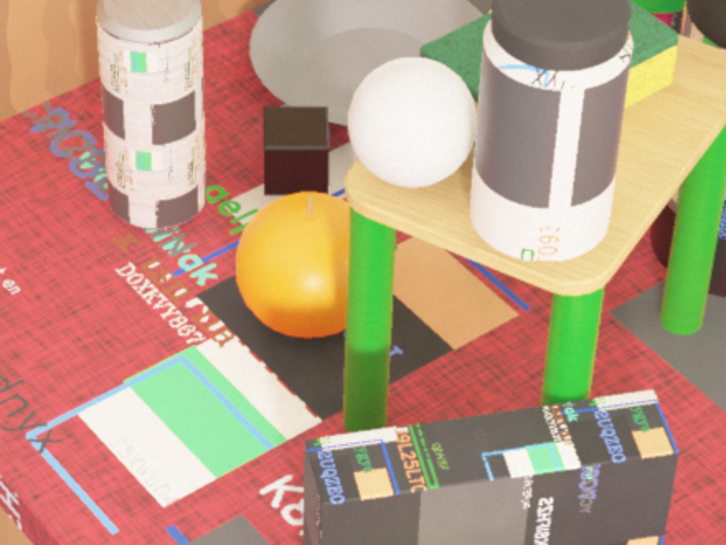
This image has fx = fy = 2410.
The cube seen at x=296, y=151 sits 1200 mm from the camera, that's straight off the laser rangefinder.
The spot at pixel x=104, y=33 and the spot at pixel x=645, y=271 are 288 mm apart.
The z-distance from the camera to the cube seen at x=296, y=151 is 1200 mm.
